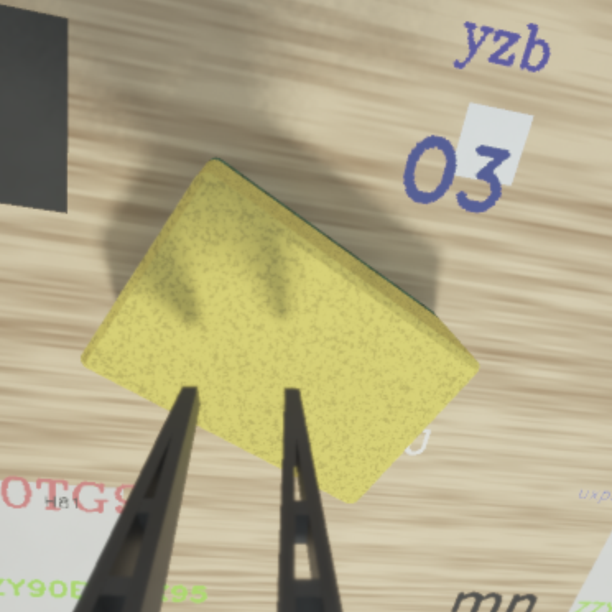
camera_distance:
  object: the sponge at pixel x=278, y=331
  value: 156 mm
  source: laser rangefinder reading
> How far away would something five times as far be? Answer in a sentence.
Going by the figure you gave, it's 780 mm.
